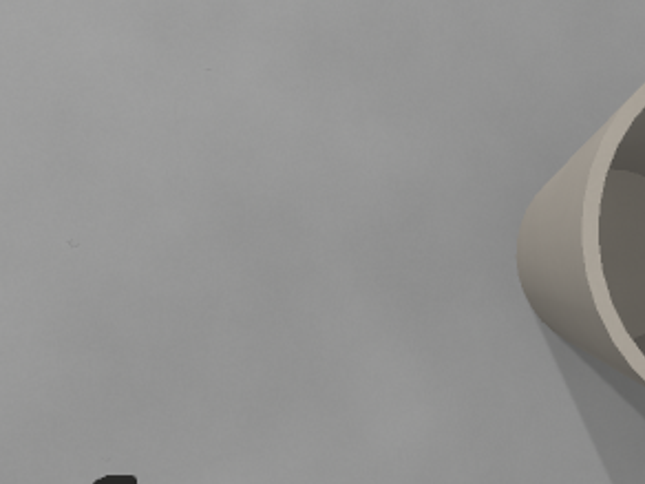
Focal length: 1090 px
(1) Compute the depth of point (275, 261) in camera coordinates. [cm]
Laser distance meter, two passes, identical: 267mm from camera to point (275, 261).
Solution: 26.7 cm.
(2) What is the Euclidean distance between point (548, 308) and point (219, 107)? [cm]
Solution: 9.3 cm.
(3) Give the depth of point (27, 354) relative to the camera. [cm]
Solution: 26.2 cm.
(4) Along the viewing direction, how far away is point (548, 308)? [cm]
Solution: 24 cm.
